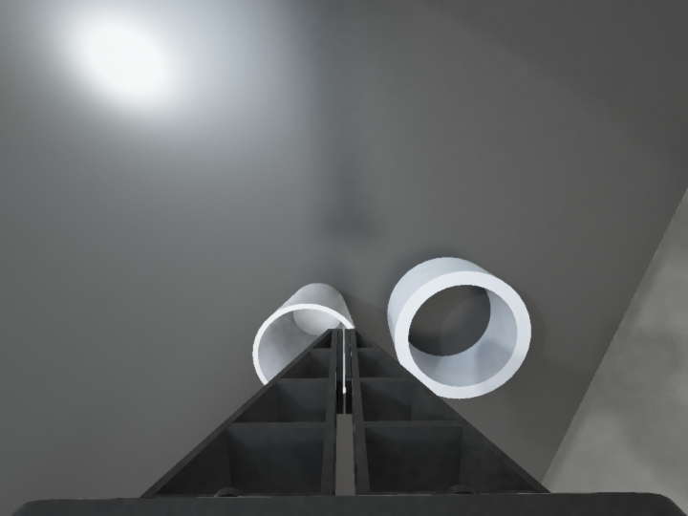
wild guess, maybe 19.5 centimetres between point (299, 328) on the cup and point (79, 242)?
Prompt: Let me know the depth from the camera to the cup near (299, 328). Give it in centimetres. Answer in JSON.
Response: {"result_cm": 30.1}

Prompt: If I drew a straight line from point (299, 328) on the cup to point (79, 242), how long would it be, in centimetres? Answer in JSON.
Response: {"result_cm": 18.9}

